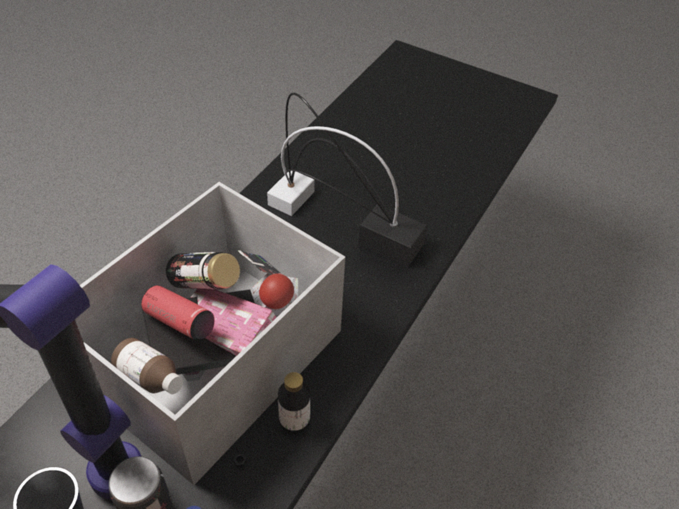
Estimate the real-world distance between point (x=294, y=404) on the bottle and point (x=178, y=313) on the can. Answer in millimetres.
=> 244
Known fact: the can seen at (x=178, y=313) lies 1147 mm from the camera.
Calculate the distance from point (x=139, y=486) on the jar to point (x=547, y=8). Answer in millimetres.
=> 3752
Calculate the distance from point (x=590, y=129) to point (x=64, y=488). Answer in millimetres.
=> 2854
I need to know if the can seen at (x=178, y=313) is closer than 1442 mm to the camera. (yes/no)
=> Yes.
